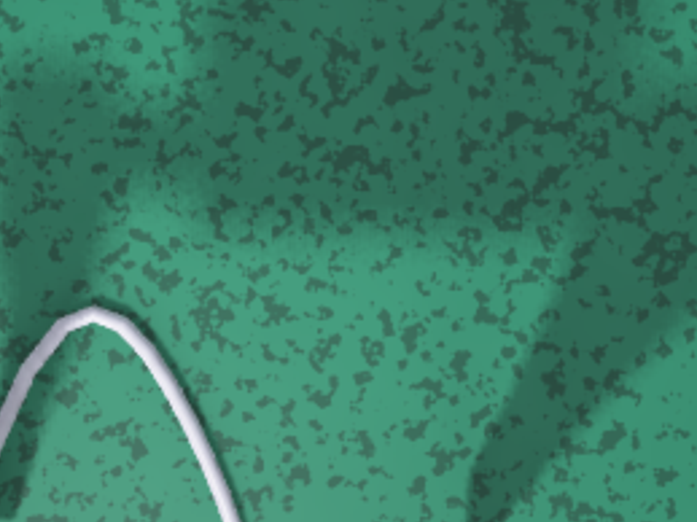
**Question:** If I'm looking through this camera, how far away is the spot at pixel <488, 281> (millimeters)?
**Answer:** 152 mm

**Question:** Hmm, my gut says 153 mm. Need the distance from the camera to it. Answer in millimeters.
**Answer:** 152 mm

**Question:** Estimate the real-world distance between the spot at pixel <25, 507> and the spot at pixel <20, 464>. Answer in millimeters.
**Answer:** 9 mm

